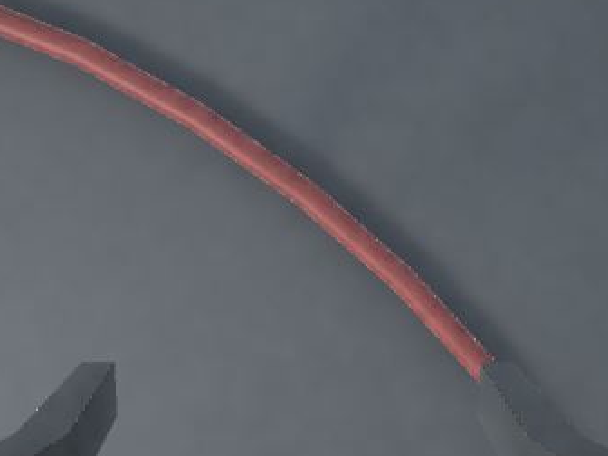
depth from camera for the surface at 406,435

18.8 cm

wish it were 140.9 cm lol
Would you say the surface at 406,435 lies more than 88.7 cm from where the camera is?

no

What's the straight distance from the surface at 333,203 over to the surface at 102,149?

5.5 cm

